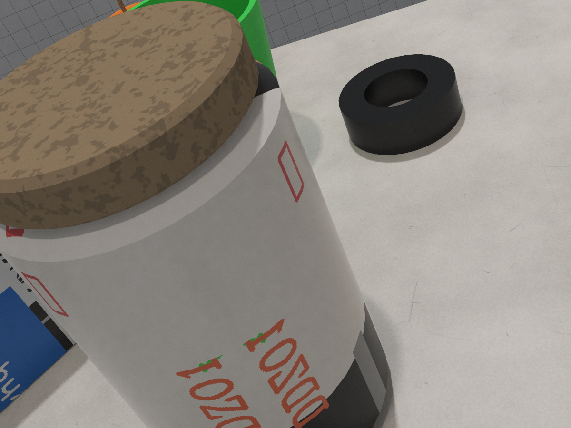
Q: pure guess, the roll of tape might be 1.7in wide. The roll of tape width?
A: approximately 2.2in
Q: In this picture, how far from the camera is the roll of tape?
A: approximately 12.9in
